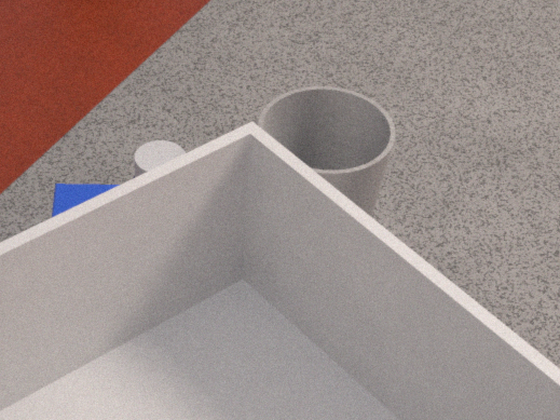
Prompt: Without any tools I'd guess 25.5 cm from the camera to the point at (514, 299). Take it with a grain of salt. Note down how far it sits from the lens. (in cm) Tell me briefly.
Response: Close to 95.7 cm.

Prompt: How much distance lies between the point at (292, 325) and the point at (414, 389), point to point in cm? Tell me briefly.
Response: Around 10.6 cm, point to point.

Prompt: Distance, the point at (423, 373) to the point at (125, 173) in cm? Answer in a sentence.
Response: The distance is about 28.7 cm.

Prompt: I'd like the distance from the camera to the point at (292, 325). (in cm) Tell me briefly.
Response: 92.7 cm.

